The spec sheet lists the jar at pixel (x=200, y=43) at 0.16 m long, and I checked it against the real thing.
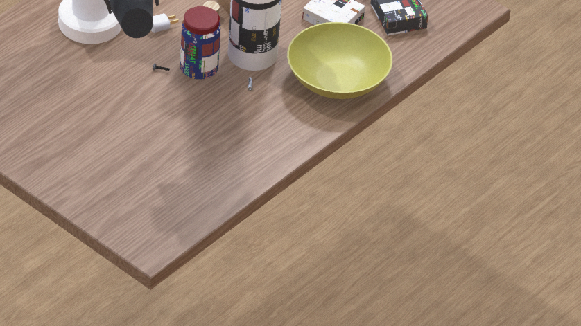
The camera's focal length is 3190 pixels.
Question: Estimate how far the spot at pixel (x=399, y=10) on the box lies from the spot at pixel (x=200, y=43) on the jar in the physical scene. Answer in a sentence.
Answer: It comes to 0.49 m.

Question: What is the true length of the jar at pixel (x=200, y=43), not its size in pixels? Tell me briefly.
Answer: 0.16 m end to end.

